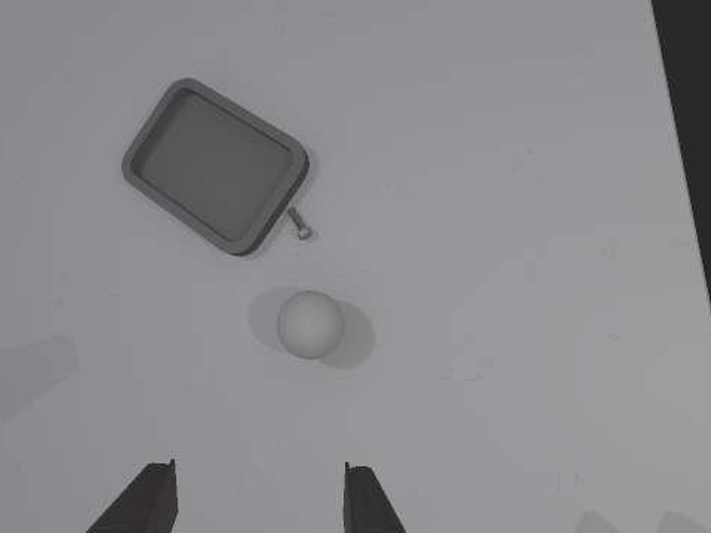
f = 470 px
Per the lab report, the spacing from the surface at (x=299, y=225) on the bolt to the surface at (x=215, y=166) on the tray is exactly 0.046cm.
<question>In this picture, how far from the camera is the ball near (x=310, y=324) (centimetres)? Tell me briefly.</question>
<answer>Estimated at 26.9cm.</answer>
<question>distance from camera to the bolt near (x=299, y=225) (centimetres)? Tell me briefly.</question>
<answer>31.6cm, roughly.</answer>
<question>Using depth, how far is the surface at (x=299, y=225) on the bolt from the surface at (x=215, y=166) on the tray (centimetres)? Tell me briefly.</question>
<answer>0.046cm can't be right. It looks like about 8.3cm.</answer>
